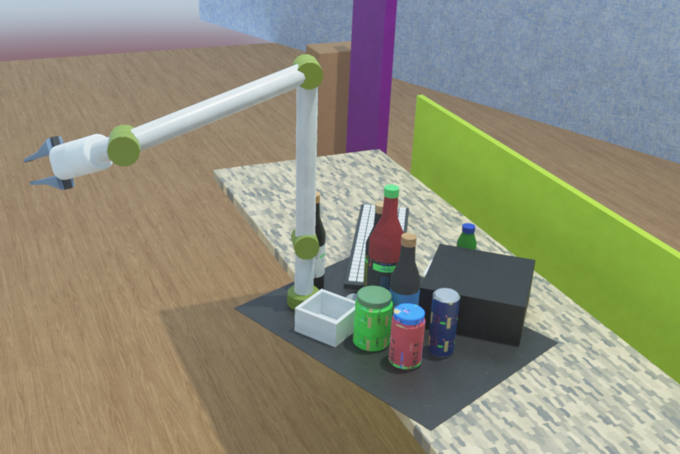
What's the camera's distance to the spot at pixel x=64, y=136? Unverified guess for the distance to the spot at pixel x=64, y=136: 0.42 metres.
4.52 metres
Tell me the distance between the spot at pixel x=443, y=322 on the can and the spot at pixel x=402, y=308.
0.09 metres
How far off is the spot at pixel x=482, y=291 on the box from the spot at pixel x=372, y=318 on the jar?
0.25 metres
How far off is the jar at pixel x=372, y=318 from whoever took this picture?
1.72 metres
